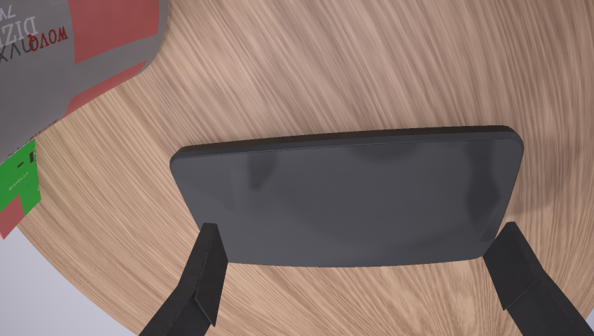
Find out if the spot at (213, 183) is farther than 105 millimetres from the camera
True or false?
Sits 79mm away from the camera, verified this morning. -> False.
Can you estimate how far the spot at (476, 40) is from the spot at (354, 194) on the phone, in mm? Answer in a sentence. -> It comes to 50 millimetres.
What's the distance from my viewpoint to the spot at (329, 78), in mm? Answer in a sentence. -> It's 63 millimetres away.
